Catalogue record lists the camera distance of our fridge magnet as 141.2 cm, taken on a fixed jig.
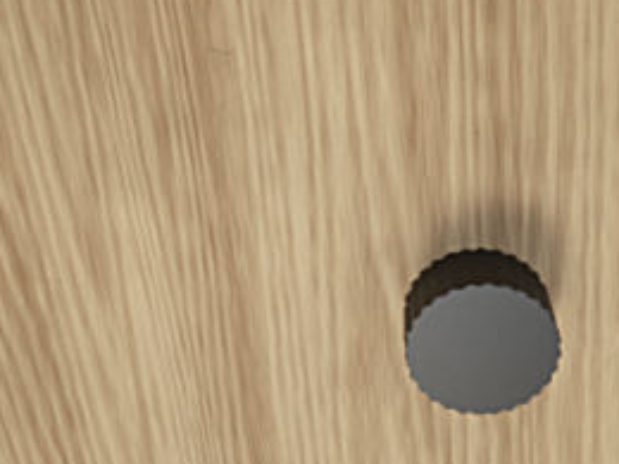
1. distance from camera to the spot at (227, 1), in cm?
About 18.8 cm.
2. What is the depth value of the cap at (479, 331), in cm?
Somewhere near 20.2 cm.
